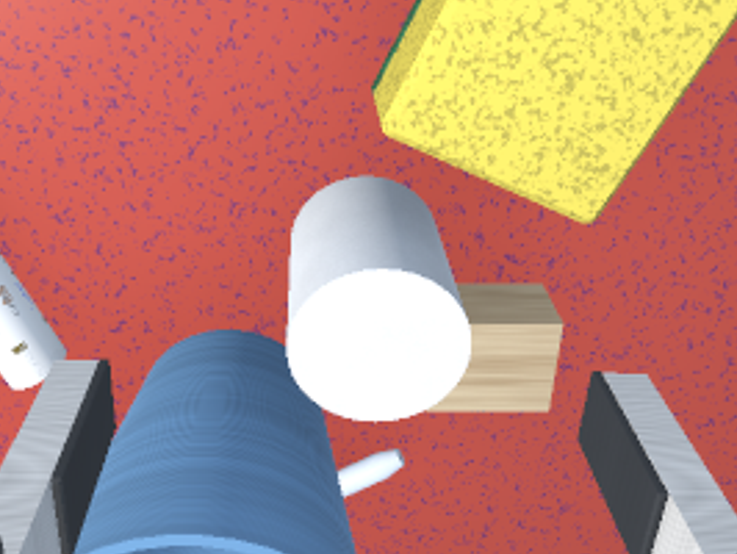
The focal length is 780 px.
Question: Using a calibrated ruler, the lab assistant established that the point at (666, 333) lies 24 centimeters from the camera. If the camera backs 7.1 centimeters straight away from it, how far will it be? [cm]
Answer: 31.1 centimeters.

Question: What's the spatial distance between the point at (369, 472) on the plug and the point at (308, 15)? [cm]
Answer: 14.2 centimeters.

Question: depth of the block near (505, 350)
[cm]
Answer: 21.4 centimeters.

